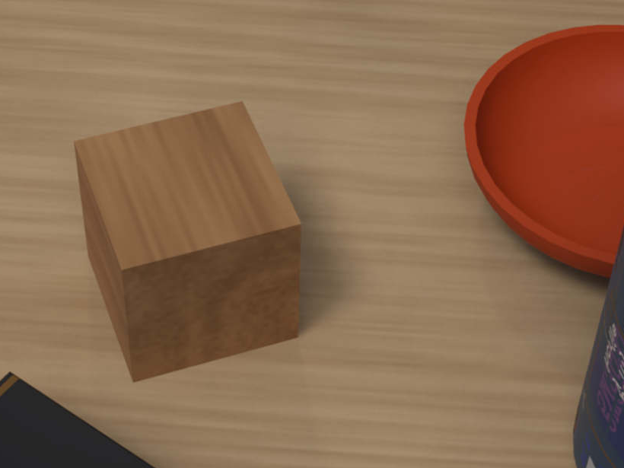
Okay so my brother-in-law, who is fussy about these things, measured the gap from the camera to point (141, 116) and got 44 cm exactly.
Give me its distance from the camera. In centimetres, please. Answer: 44 cm
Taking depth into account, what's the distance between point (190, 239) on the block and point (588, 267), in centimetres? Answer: ~9.7 cm
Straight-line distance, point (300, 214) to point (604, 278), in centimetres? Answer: ~7.9 cm
